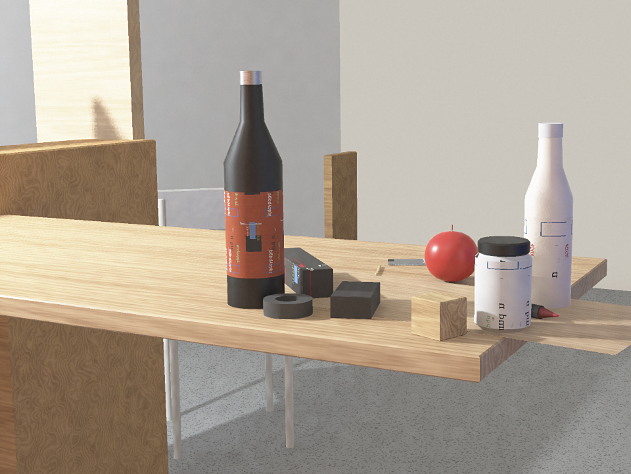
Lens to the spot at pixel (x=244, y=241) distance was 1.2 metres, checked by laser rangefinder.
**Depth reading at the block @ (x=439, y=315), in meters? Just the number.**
1.046

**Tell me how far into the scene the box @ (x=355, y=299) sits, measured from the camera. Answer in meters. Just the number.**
1.151

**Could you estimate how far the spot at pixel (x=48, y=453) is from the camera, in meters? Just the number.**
2.296

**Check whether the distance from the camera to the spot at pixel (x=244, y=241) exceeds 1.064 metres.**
yes

